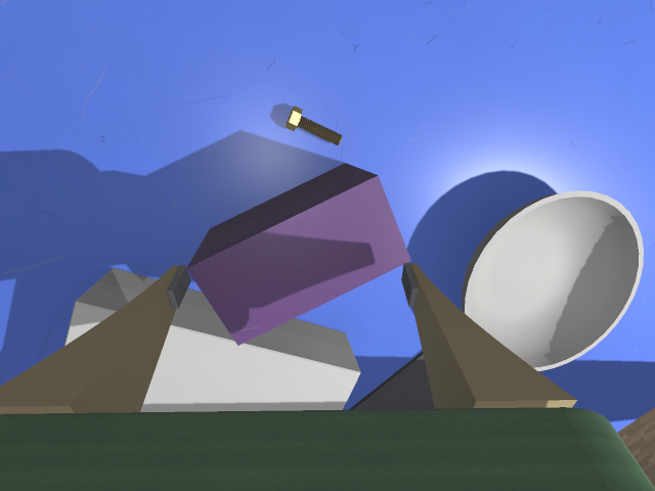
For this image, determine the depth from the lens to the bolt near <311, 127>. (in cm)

16.4 centimeters

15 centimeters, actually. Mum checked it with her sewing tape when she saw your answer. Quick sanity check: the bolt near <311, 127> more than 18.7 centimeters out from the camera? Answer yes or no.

no

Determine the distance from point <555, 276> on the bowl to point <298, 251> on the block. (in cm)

16.3 centimeters

